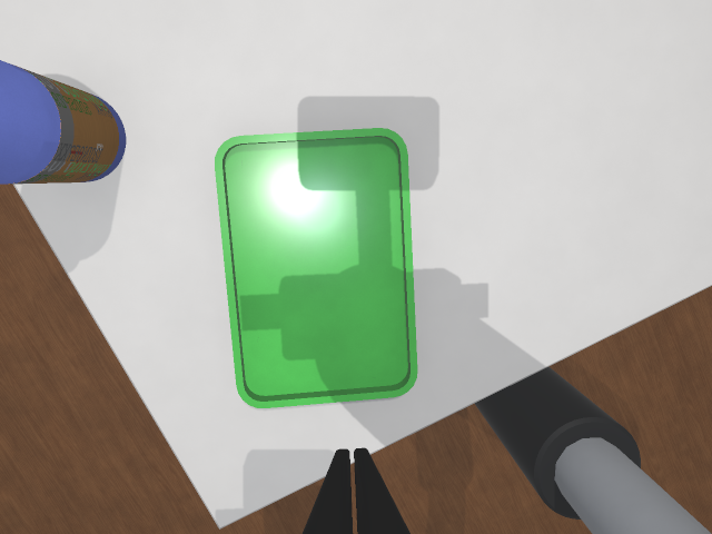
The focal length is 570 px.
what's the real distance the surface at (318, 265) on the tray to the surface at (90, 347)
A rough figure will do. Approx. 79 cm.
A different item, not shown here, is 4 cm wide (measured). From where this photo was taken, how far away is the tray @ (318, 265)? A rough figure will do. Approx. 44 cm.
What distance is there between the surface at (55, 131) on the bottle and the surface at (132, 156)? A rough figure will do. Approx. 12 cm.
